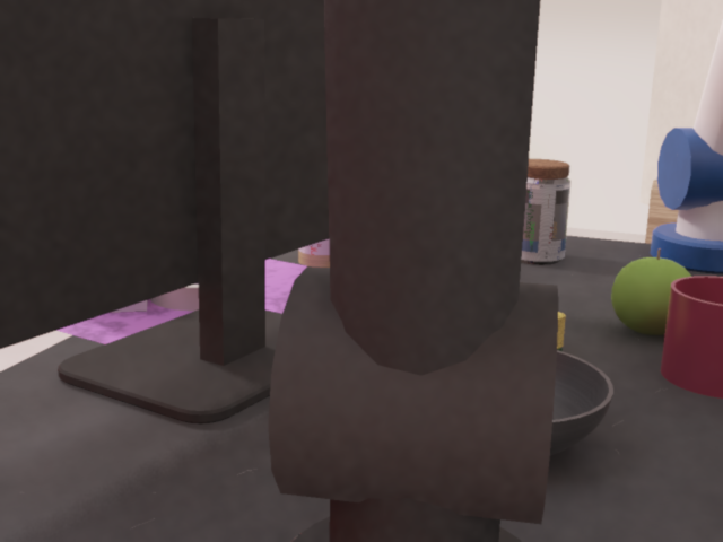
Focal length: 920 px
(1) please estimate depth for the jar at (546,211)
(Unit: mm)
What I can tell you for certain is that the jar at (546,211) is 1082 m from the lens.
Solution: 1082 m can't be right. It looks like about 1082 millimeters.
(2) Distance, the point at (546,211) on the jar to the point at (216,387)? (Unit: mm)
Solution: ~530 millimeters
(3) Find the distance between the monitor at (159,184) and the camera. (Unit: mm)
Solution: ~682 millimeters
